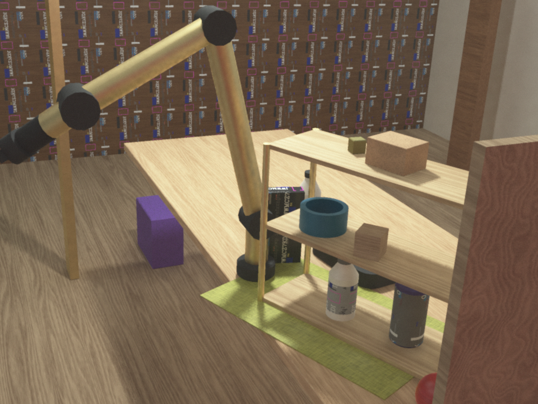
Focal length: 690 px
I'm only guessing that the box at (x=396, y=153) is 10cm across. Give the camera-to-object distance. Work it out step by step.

True span ≈ 11.0 cm
Opposite edges: (367, 144), (426, 162)
Span in the image = √((426 - 367)² + (162 - 144)²) = 62 px
Depth = focal length · true span / span in the image = 690 · 11.0 / 62 = 122.4 cm
